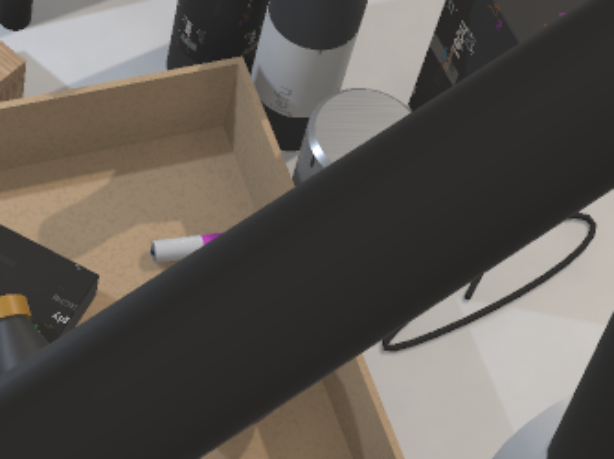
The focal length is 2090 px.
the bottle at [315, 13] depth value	1.28 m
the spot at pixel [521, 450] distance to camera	1.15 m
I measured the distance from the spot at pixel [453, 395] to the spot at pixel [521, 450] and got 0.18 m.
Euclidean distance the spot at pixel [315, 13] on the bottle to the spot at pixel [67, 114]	0.18 m
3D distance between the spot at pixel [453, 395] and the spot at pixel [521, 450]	0.18 m
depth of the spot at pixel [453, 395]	1.34 m
